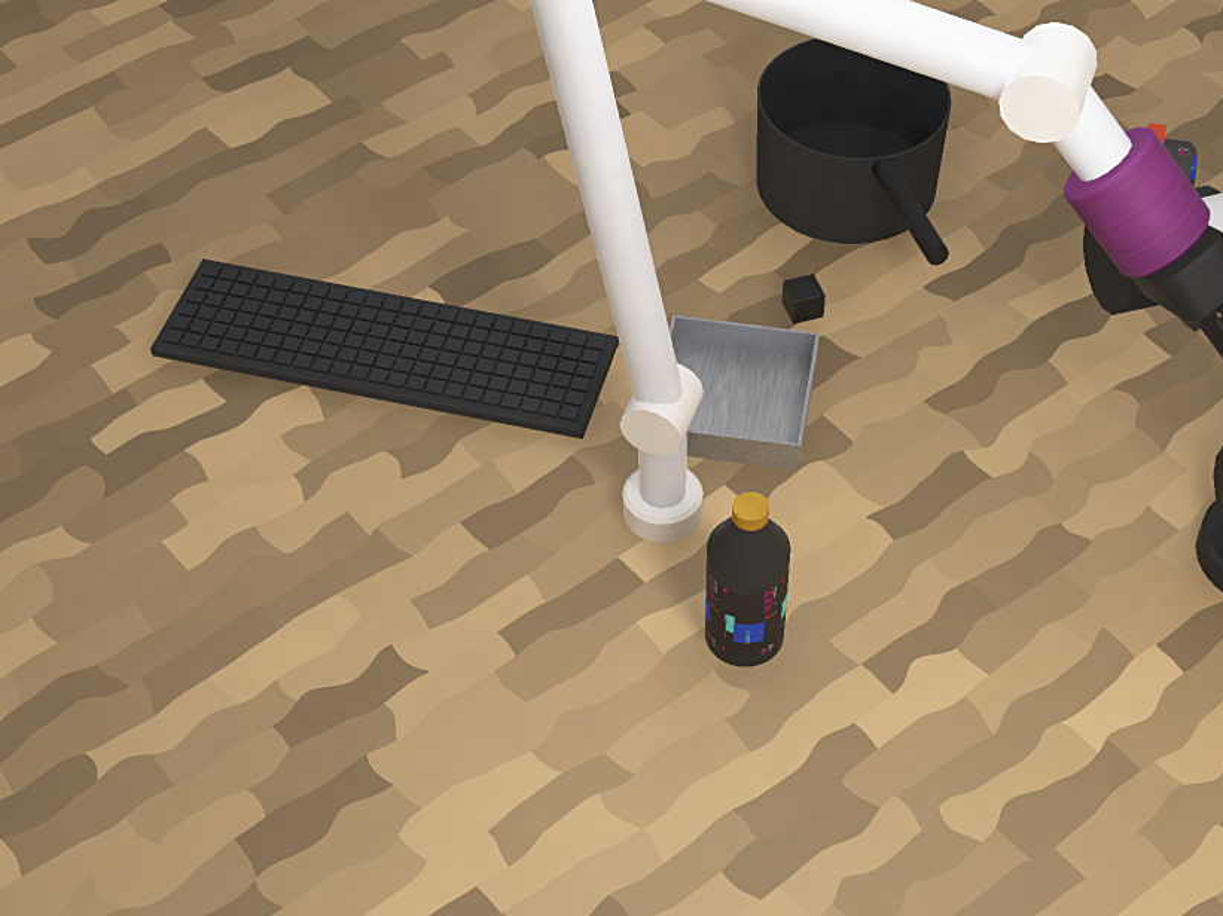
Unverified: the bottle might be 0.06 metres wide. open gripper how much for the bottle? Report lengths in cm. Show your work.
Distance ~ 157.9 cm
Opposite edges: (707, 578), (787, 581)
Size in pixels = sqrt((787 - 707)**2 + (581 - 578)**2) = 80 px
Focal length ~ 1910 px
Actual size = distance * size in pixels / focal length = 157.9 * 80 / 1910 = 6.6 cm
